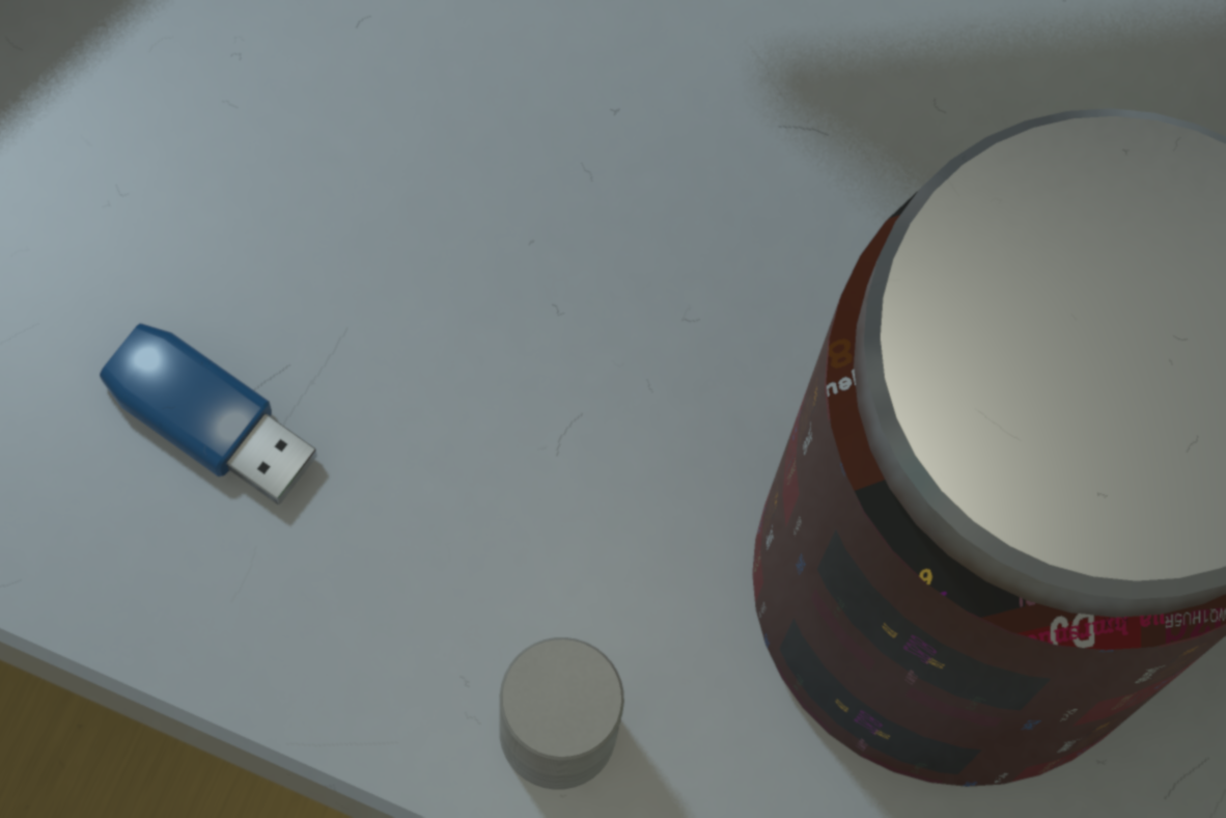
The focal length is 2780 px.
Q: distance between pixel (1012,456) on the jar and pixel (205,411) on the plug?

Taking depth into account, pixel (1012,456) on the jar and pixel (205,411) on the plug are 188 mm apart.

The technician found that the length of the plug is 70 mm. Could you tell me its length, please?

The overall length of the plug works out to 70 mm.

